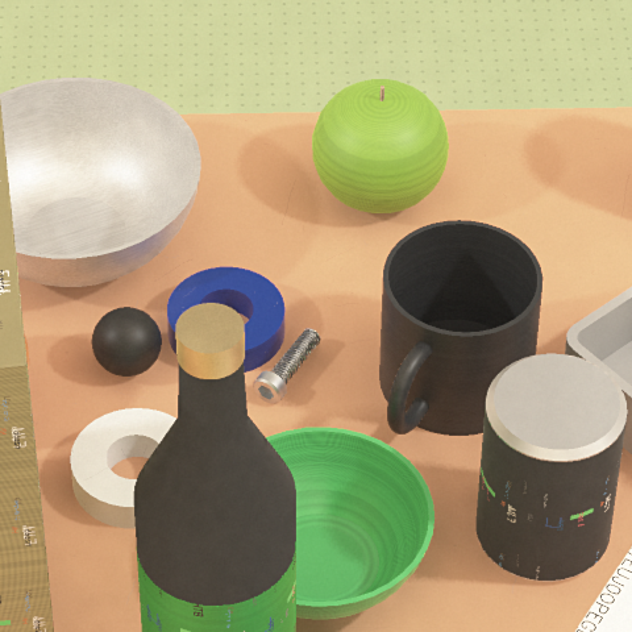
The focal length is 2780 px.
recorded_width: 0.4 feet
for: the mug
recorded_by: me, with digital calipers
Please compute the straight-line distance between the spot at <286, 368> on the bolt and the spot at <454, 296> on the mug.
0.5 feet
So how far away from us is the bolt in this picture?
7.3 feet
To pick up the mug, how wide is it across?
0.4 feet
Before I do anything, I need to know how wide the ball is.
0.2 feet
